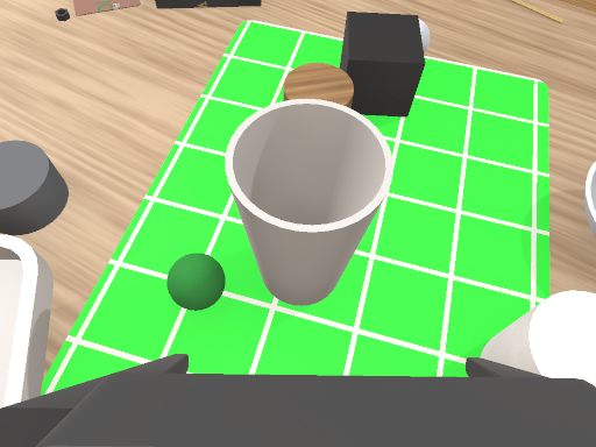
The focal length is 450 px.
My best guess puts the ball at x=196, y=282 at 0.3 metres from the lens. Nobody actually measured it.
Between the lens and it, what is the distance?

0.227 metres, roughly.

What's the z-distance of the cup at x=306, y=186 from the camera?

Somewhere near 0.236 metres.

